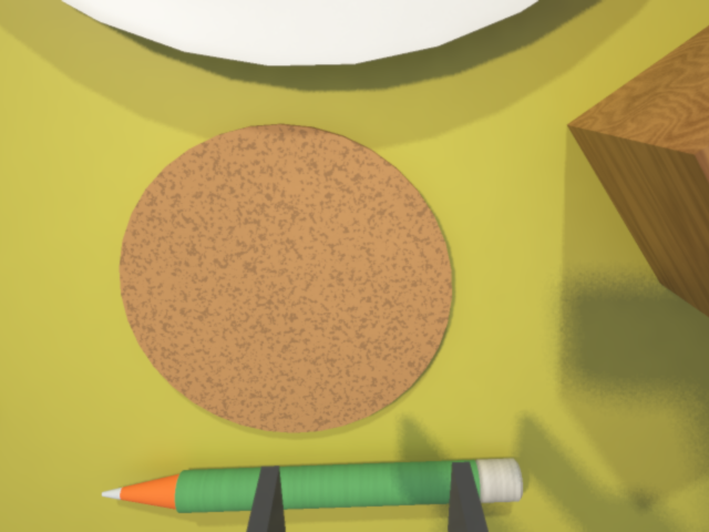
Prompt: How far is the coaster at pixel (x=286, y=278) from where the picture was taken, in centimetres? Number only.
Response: 16.1

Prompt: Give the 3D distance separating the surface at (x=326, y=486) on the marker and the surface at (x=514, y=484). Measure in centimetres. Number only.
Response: 6.4

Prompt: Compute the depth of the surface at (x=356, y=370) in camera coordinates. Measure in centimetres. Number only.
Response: 17.1

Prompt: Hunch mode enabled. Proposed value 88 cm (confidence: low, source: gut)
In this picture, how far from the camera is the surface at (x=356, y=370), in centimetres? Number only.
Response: 17.1

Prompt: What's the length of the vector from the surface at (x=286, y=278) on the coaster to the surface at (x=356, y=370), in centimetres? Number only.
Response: 3.9

